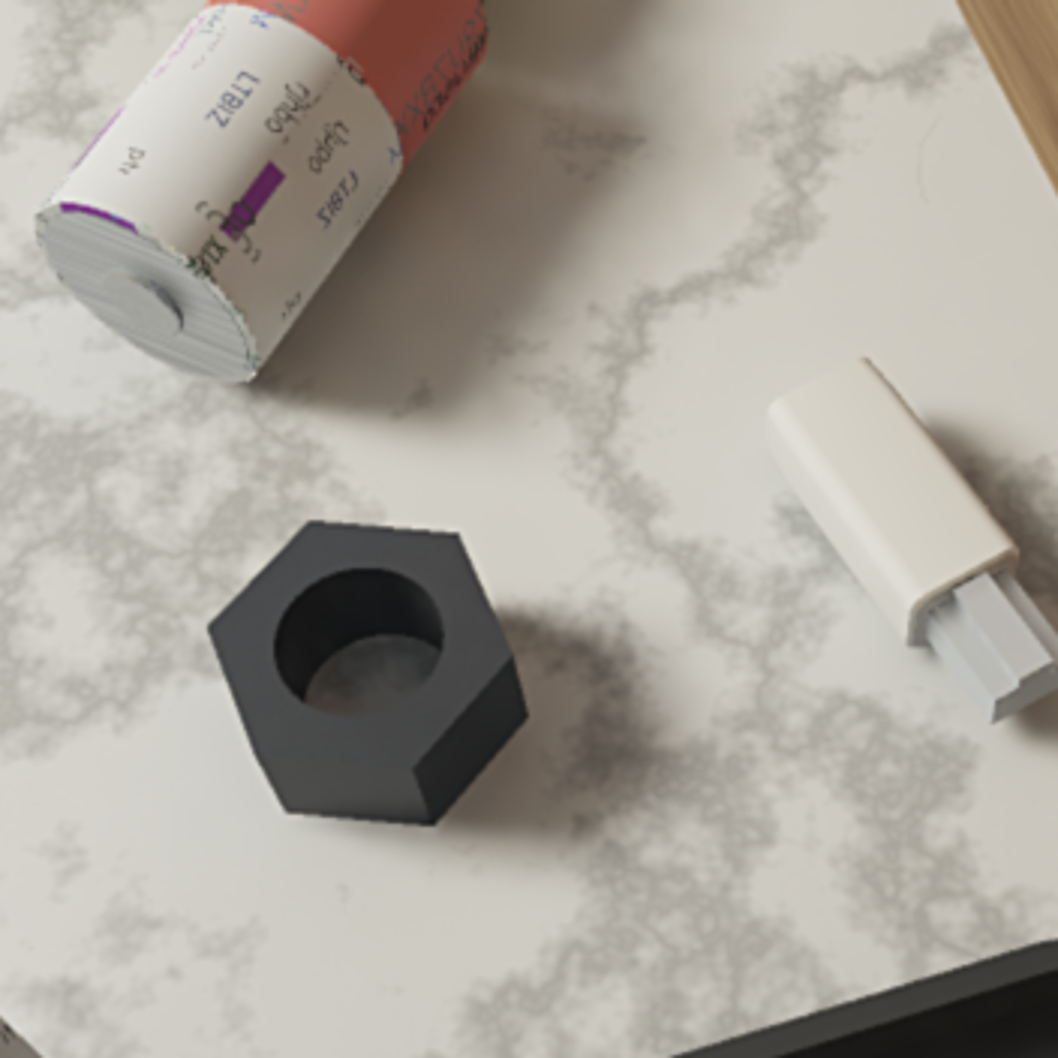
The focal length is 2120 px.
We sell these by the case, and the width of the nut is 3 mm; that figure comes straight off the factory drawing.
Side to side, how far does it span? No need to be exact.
Roughly 3 centimeters. The 3 mm figure must have the wrong number or unit.
